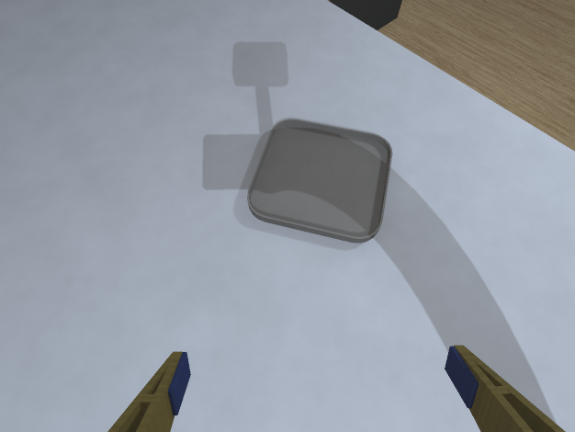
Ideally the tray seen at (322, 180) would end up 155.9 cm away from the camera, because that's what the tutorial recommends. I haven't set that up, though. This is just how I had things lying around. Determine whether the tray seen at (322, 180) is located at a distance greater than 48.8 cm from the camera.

no

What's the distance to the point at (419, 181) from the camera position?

41 cm

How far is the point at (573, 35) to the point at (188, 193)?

212 cm

